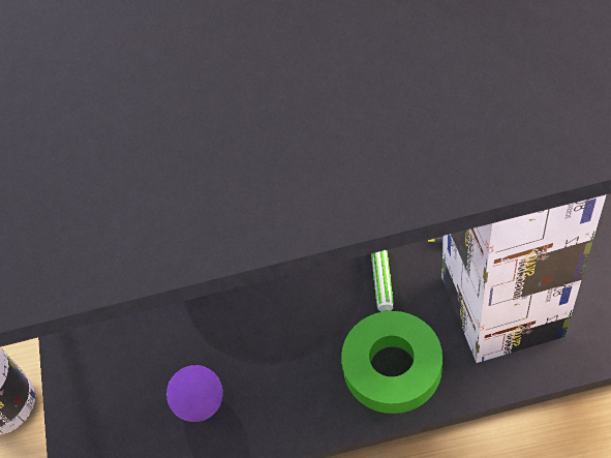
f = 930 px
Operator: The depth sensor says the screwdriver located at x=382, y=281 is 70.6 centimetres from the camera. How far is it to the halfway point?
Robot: 35.3 centimetres.
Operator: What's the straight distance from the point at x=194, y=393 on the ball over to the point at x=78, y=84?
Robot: Approximately 24.2 centimetres.
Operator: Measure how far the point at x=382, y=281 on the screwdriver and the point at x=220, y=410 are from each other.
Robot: Approximately 15.3 centimetres.
